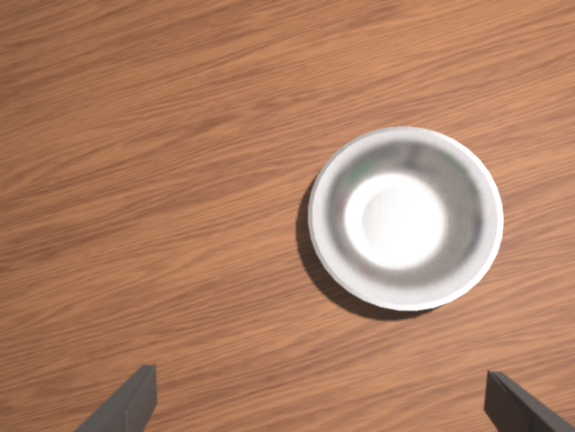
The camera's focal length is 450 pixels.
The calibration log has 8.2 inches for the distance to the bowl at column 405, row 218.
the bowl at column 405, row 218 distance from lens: 8.2 inches.
